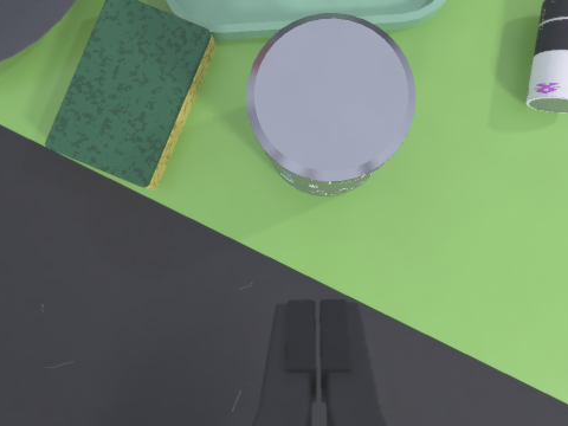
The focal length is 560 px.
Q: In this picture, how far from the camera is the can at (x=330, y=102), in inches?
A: 9.4 in.
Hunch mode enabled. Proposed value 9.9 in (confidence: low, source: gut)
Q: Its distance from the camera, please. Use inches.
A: 9.4 in.
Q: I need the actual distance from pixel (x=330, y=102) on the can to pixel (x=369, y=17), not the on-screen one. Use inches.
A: 4.9 in.
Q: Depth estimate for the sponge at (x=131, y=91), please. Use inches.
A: 13.1 in.
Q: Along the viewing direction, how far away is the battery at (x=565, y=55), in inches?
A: 12.3 in.
